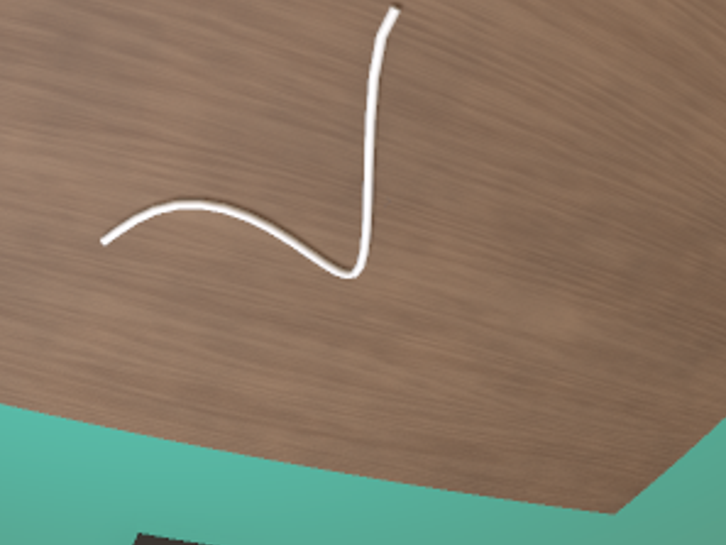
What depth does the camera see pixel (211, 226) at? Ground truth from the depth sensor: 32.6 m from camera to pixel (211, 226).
That 32.6 m doesn't fit this picture. I'd estimate 32.6 cm.
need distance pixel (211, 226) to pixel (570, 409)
~25.9 cm
